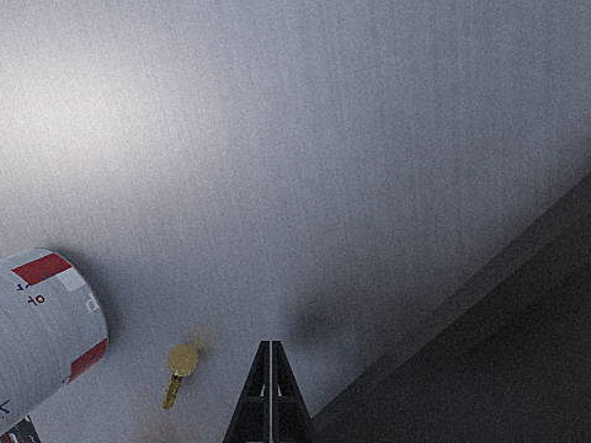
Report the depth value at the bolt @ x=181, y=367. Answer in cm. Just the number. 13.3
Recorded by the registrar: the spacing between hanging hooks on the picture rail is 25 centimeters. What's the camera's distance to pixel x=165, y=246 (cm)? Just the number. 13
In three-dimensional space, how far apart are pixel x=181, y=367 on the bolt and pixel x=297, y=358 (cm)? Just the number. 4.7
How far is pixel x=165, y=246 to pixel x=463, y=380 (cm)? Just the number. 10.7
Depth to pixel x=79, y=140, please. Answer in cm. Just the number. 13
